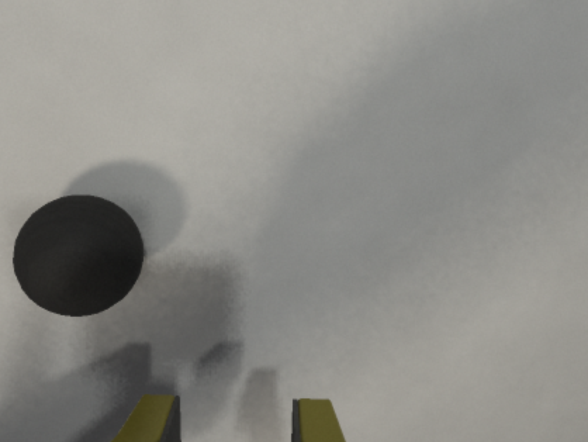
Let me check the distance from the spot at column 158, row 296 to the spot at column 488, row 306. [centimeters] 16.8
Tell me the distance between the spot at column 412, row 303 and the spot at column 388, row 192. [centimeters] 6.6
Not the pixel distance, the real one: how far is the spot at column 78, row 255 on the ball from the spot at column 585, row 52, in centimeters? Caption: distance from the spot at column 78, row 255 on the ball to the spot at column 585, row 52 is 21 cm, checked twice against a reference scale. 21
